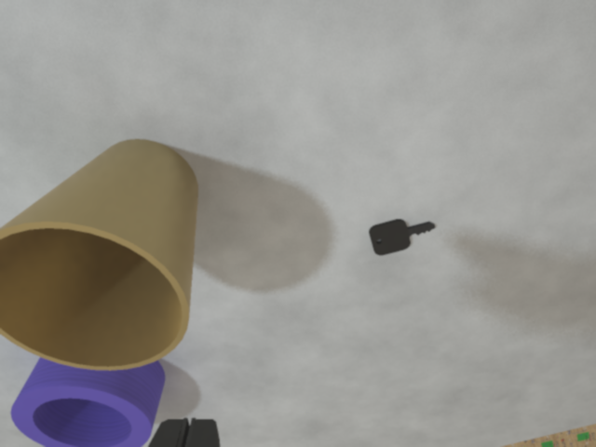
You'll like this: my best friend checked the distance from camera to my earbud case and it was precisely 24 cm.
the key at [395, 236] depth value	28.4 cm
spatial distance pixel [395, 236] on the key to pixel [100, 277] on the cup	18.8 cm
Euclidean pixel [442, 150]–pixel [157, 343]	19.5 cm
